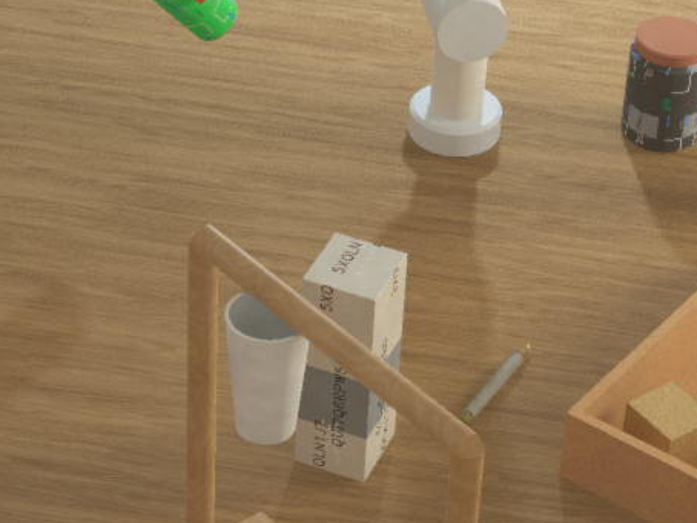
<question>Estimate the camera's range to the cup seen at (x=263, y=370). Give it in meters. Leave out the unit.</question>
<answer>2.07</answer>
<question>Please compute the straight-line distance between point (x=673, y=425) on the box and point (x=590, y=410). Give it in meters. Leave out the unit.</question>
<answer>0.07</answer>
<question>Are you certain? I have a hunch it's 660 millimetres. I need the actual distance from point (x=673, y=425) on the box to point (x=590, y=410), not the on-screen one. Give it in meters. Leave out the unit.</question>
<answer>0.07</answer>
